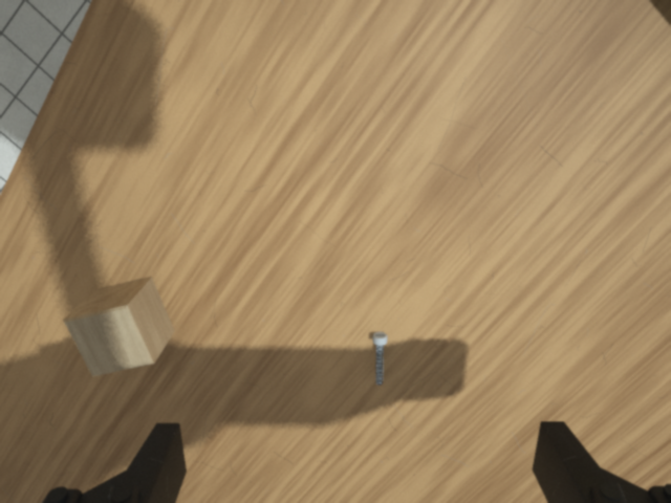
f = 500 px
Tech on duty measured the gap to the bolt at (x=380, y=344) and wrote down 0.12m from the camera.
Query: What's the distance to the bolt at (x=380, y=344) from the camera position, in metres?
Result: 0.12m
